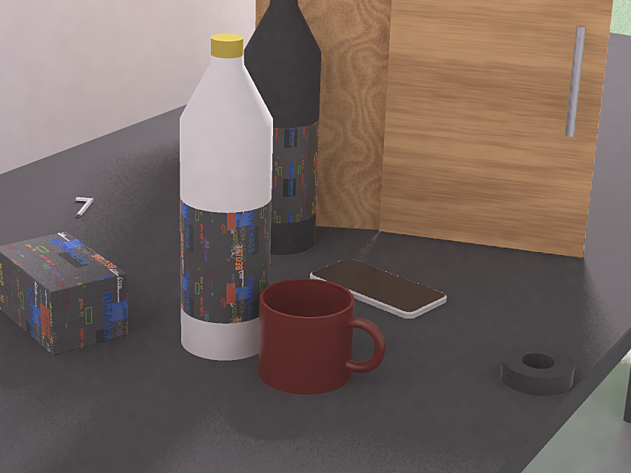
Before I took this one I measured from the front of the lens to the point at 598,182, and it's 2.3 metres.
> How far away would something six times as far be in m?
13.8 metres
